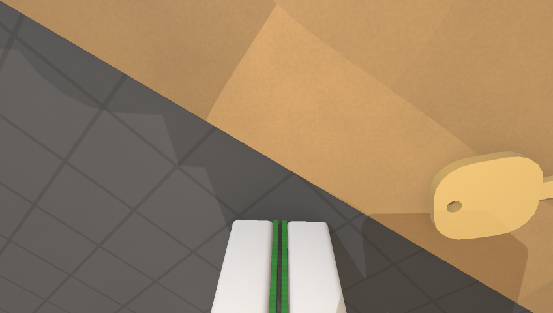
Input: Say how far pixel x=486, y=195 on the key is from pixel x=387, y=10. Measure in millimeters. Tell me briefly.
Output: Roughly 56 mm in a straight line.
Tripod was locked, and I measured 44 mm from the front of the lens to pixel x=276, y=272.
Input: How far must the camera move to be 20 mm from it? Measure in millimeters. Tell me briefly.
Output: It works out to 24 mm.
